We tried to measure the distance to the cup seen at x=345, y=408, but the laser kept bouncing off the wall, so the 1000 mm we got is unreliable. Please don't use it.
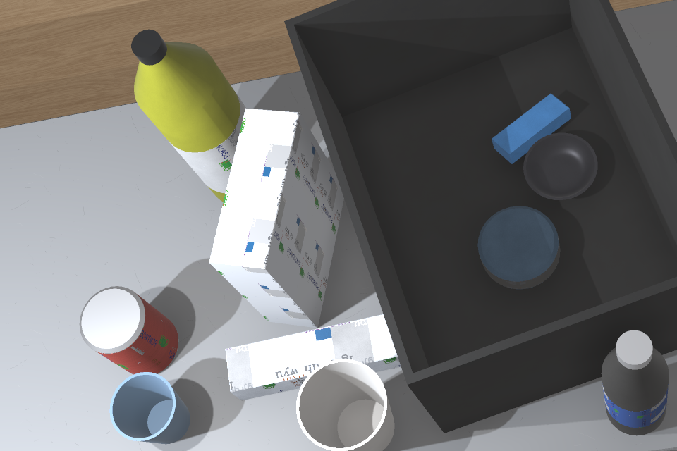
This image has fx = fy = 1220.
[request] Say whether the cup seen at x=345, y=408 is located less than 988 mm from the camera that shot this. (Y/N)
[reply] N
